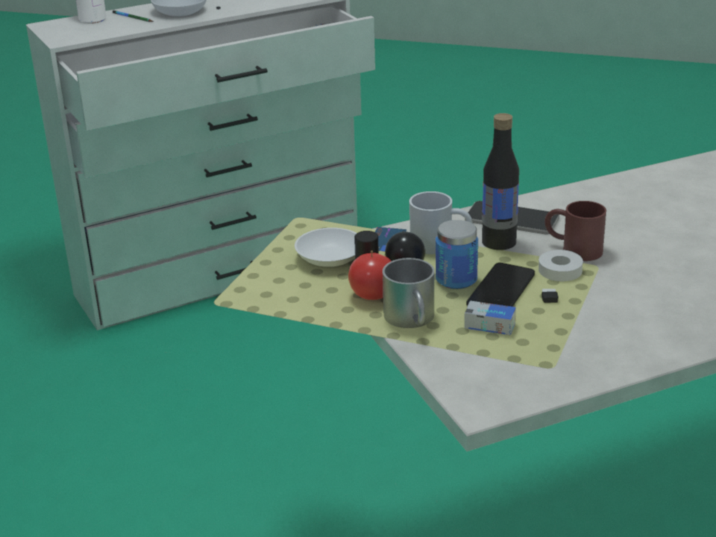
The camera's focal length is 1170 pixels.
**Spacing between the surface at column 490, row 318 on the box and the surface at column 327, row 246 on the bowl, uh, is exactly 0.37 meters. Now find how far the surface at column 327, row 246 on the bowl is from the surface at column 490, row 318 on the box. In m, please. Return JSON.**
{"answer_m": 0.37}

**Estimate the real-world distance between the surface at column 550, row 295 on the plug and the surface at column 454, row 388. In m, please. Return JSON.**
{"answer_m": 0.28}

